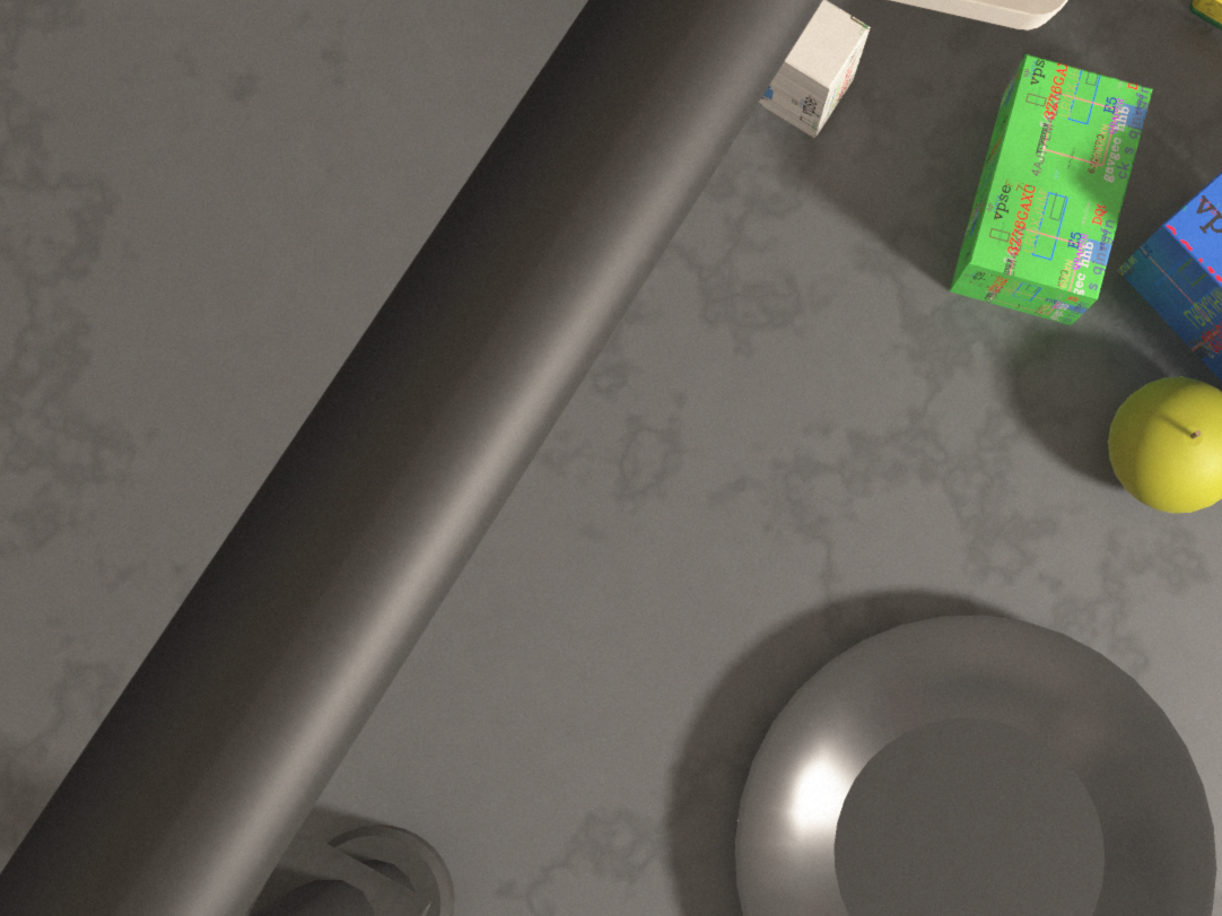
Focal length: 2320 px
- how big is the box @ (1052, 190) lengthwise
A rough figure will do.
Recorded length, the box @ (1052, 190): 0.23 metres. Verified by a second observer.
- 0.23 metres
